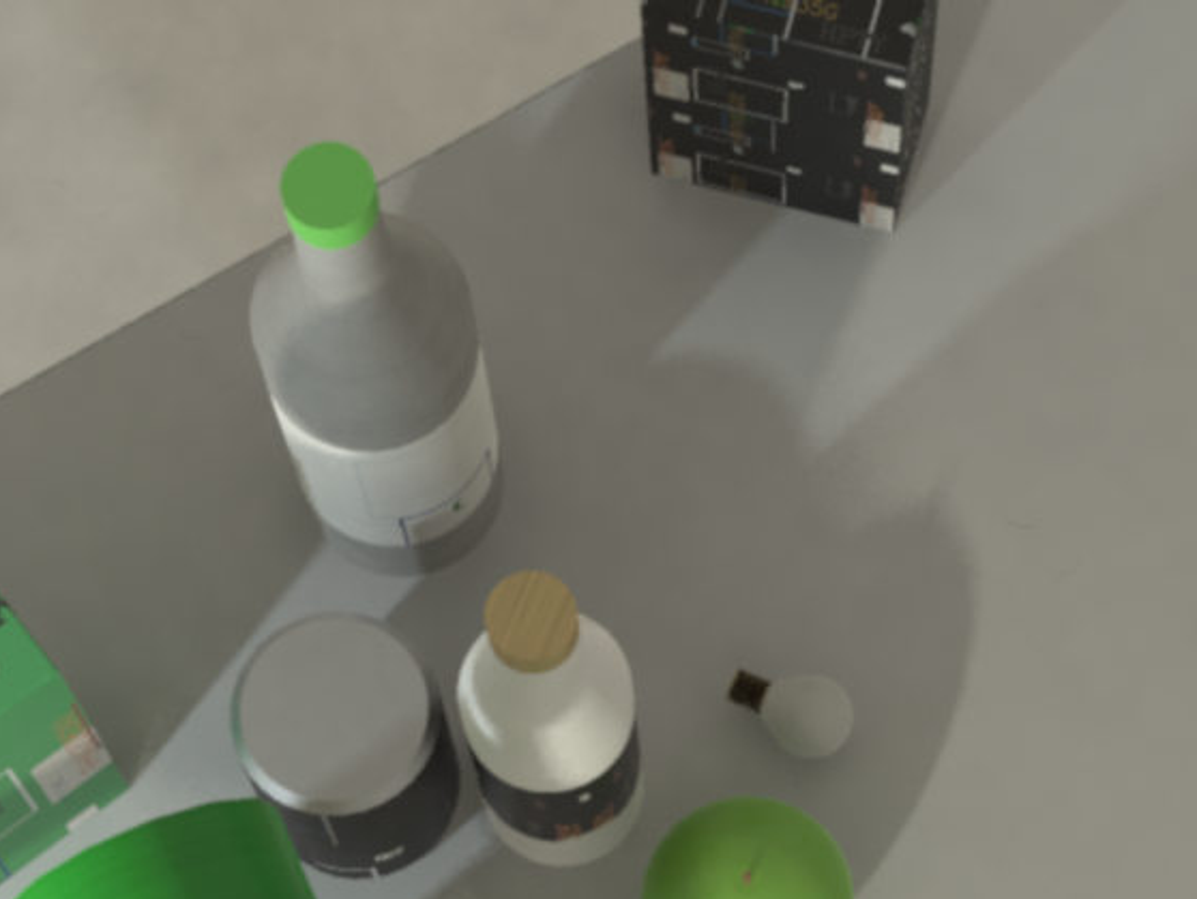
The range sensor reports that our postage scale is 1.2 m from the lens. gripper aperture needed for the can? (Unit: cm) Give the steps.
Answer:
Depth ≈ 146.4 cm
Edges: (250, 778), (445, 712)
Apparent span = sqrt((445 - 250)^2 + (778 - 712)^2) = 206 px
Focal length ≈ 4190 px
Real span = depth * apparent span / focal length = 146.4 * 206 / 4190 = 7.2 cm
